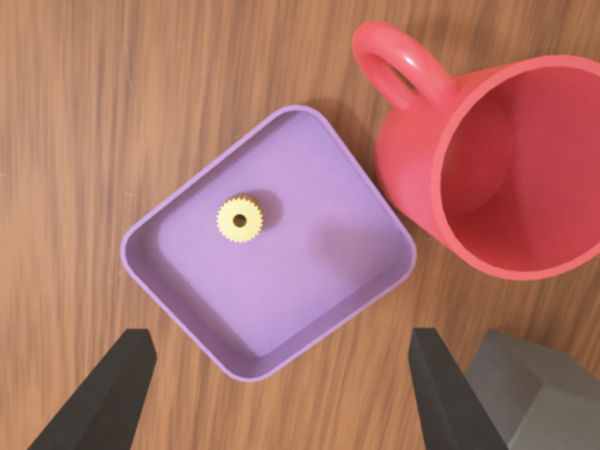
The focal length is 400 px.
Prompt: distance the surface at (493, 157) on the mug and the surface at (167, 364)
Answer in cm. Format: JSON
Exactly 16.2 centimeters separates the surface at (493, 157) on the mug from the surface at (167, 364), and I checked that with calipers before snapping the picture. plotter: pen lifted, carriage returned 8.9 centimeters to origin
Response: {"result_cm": 16.2}

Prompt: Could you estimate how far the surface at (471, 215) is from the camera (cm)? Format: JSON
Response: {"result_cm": 16}

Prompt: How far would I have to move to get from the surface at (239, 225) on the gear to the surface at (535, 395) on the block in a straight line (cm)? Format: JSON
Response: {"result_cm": 12.4}

